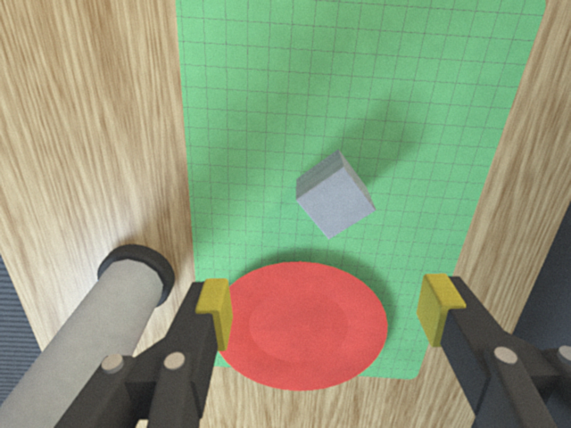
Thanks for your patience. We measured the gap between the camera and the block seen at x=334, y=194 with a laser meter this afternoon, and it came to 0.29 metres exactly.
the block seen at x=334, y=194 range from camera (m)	0.29
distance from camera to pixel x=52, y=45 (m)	0.289
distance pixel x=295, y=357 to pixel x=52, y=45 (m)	0.408
